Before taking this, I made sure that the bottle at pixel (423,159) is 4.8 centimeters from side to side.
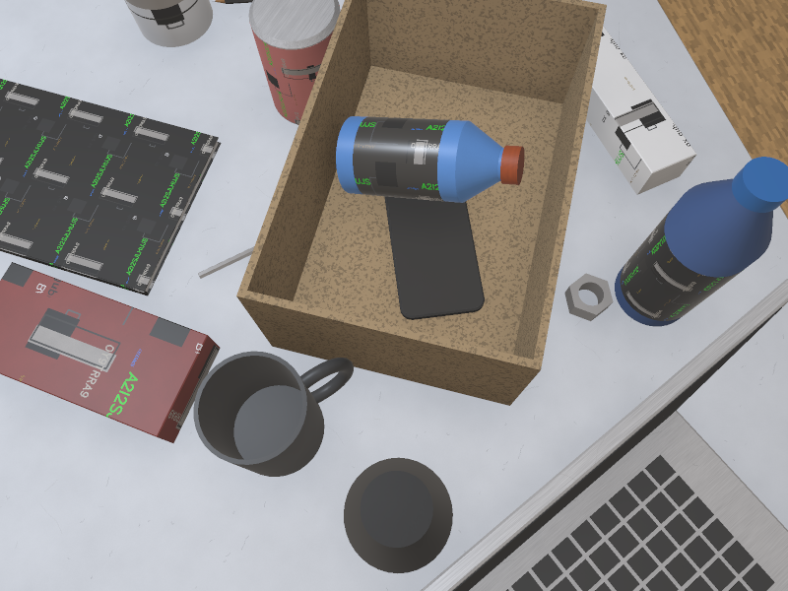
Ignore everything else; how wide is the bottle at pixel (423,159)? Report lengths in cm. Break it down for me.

Actual span ≈ 4.8 cm (given)
There's nothing to calculate: the width is 4.8 cm.
